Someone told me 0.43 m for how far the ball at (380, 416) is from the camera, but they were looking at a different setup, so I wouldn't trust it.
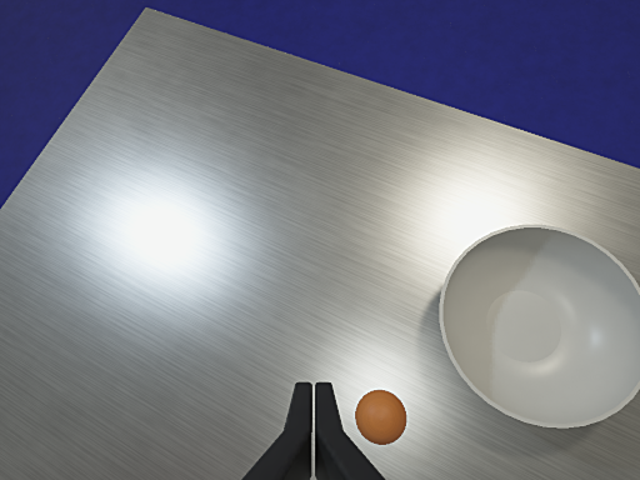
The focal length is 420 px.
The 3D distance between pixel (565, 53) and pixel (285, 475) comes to 1.77 m.
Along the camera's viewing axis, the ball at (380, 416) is 0.33 m out.
